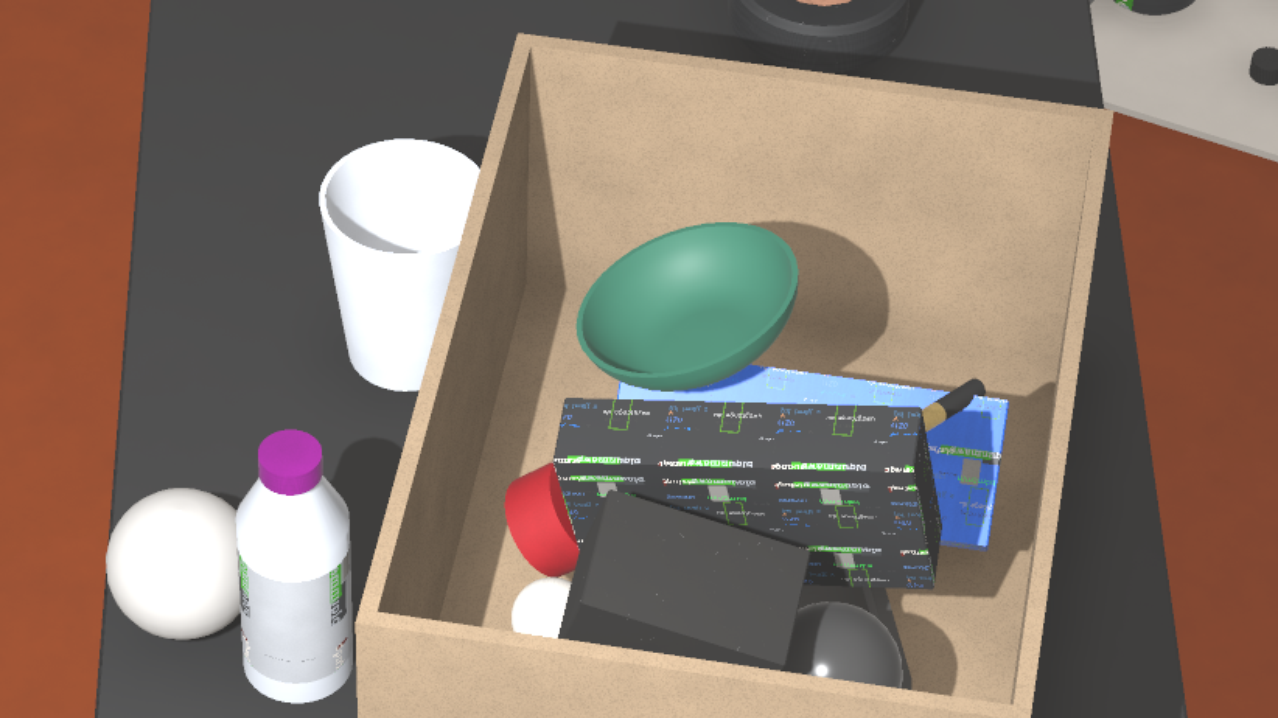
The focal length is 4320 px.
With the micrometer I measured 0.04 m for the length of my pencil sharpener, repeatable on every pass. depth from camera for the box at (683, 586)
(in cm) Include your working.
Actual span: about 10.3 cm
Endpoints: (576, 561), (795, 616)
Span in pixels = sqrt((795 - 576)^2 + (616 - 561)^2) = 226 px
Depth = focal length * actual span / span in pixels = 4320 * 10.3 / 226 = 196.9 cm
